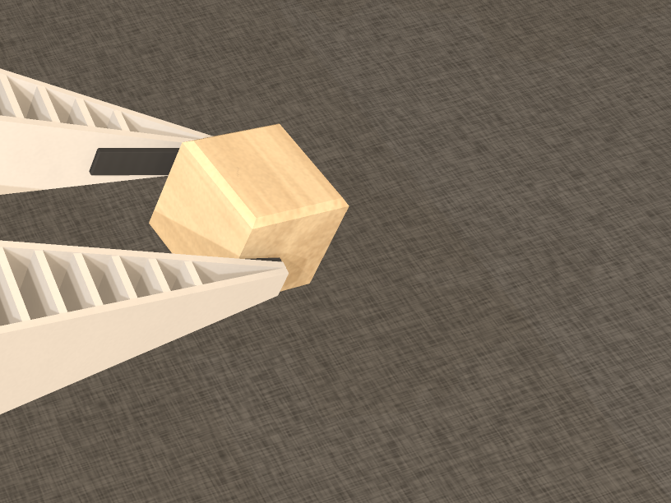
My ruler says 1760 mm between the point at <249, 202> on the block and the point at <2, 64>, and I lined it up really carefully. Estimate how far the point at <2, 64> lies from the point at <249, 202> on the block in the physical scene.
1760 mm

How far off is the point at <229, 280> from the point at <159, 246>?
Around 1465 mm

